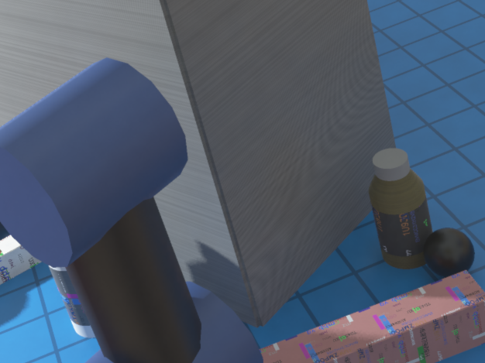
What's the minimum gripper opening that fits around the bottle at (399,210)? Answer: approximately 0.046 m
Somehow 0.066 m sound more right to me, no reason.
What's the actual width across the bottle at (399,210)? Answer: approximately 0.046 m
